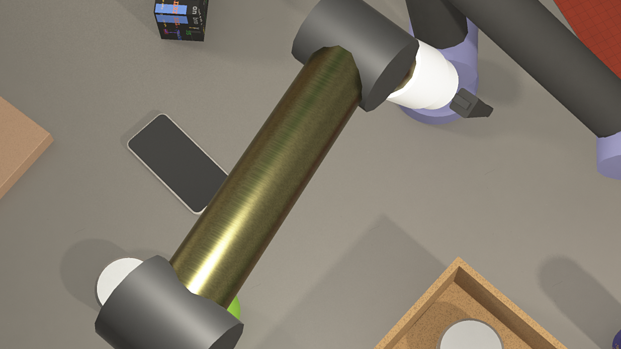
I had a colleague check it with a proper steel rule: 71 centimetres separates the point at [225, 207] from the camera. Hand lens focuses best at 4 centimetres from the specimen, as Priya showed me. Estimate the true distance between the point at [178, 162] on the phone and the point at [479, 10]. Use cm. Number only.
38
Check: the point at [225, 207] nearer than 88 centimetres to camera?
Yes.
